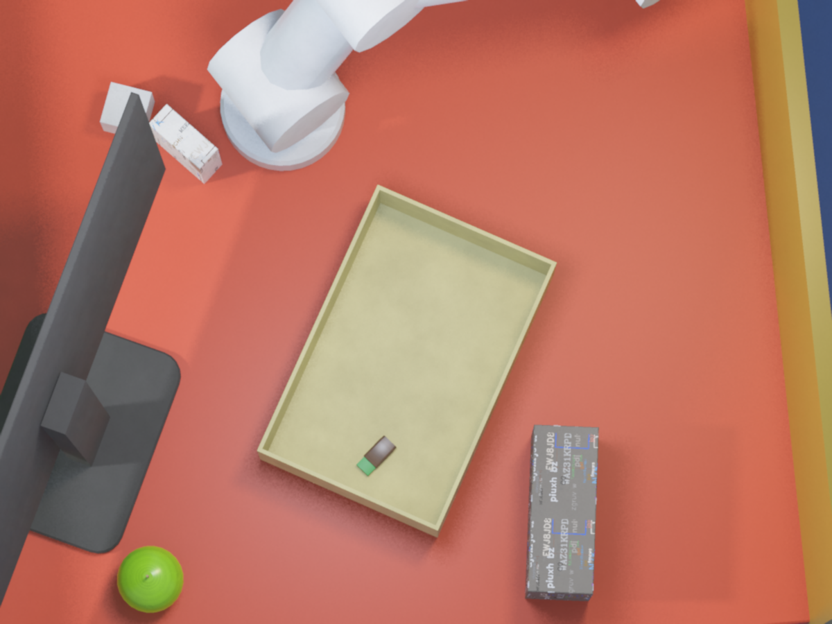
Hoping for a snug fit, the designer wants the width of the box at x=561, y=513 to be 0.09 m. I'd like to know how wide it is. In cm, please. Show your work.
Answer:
Distance ≈ 345.6 cm
Opposite edges: (528, 511), (596, 514)
Size in pixels = sqrt((596 - 528)^2 + (514 - 511)^2) = 68 px
Focal length ≈ 3450 px
Real size = distance * size in pixels / focal length = 345.6 * 68 / 3450 = 6.8 cm
